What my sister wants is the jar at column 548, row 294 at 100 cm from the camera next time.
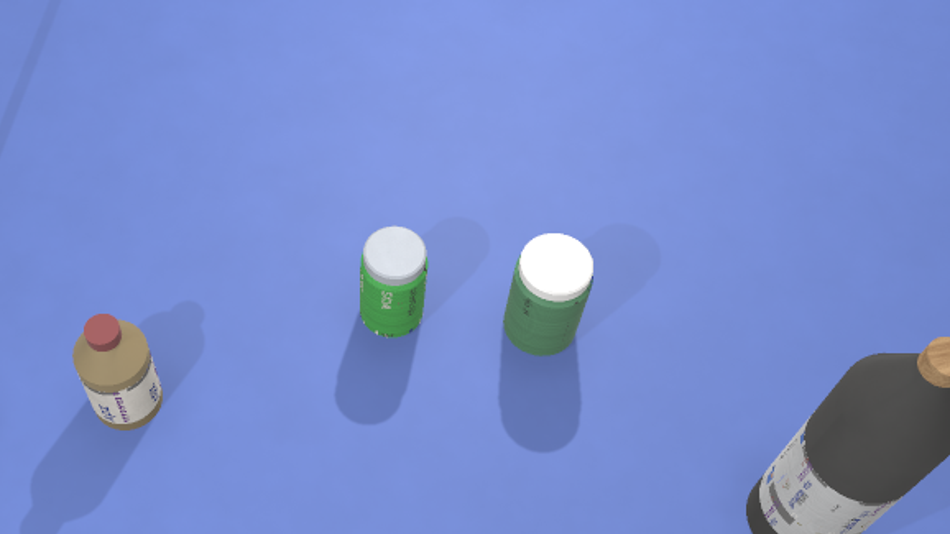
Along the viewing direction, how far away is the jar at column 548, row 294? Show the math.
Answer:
Actual span ~ 6.8 cm
Endpoints: (511, 282), (585, 306)
Span in the image = sqrt((585 - 511)**2 + (306 - 282)**2) = 78 px
Focal length ~ 1160 px
Distance from the camera = focal length * actual span / span in the image = 1160 * 6.8 / 78 = 101.1 cm
